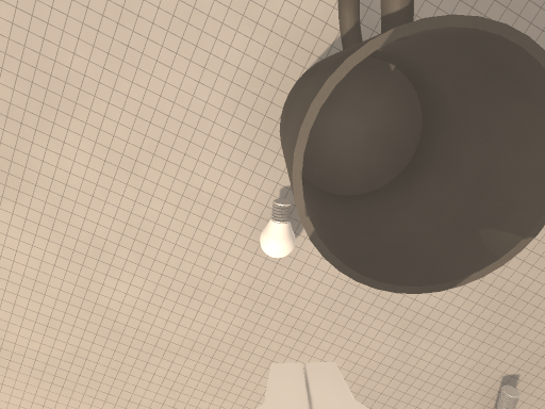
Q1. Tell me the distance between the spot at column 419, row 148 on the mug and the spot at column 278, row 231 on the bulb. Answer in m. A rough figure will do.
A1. In the real scene, the spot at column 419, row 148 on the mug and the spot at column 278, row 231 on the bulb are separated by 0.1 metres, point to point.

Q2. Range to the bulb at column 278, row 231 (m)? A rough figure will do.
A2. The camera sees the bulb at column 278, row 231 at a depth of 0.21 metres.

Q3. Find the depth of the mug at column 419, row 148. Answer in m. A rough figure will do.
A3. The mug at column 419, row 148 has a depth from the camera of 0.21 metres.

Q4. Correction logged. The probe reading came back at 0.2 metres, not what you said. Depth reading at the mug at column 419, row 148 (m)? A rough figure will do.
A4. The mug at column 419, row 148 is at a depth of 0.2 metres.

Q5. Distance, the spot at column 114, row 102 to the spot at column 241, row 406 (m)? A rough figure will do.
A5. The 3D distance between the spot at column 114, row 102 and the spot at column 241, row 406 comes to 0.24 metres.

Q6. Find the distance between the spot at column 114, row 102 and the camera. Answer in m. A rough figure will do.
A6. The distance from the camera to the spot at column 114, row 102 is 0.2 metres.

